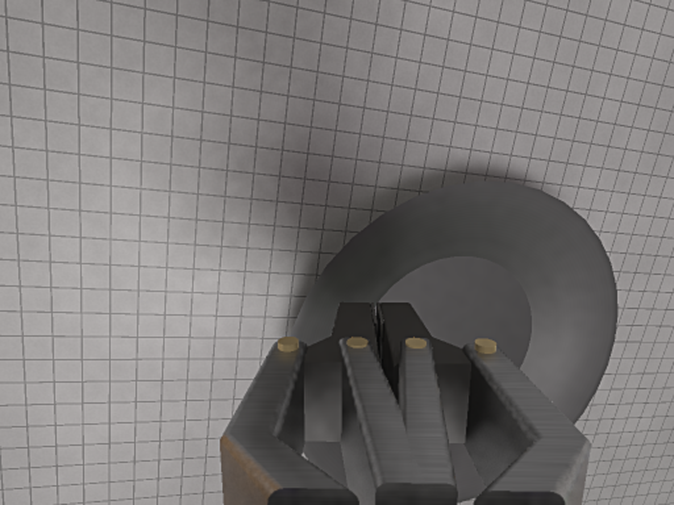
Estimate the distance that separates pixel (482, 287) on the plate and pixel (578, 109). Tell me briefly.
About 77 mm.
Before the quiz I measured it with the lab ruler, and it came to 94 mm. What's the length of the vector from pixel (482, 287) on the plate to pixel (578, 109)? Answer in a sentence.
I get 94 mm.
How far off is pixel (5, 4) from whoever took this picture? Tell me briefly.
Depth: 148 mm.
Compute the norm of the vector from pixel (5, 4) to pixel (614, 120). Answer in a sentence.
I get 252 mm.
